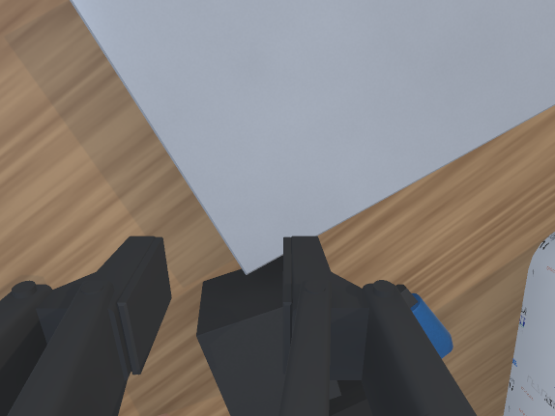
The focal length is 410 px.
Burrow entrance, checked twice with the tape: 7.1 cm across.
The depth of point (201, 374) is 19.3 cm.
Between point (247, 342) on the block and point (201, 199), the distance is 5.2 cm.
